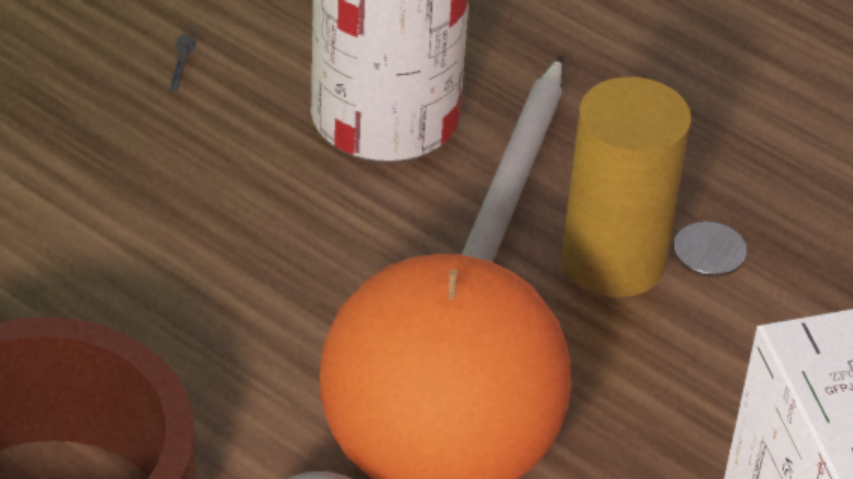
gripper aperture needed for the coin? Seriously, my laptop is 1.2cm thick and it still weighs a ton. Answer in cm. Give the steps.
Depth ≈ 84.2 cm
Edges: (673, 249), (747, 249)
Apparent span = 747 − 673 = 74 px
Focal length ≈ 2470 px
Physical span = depth × apparent span ÷ focal length = 84.2 × 74 ÷ 2470 = 2.5 cm
